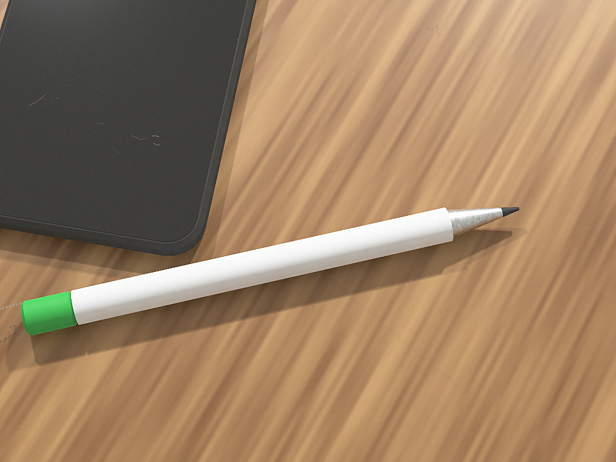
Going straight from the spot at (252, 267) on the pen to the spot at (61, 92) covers 8.2 cm.
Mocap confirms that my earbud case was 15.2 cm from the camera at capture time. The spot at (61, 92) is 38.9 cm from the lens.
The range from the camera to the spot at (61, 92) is 38.9 cm.
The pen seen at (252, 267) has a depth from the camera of 36.6 cm.
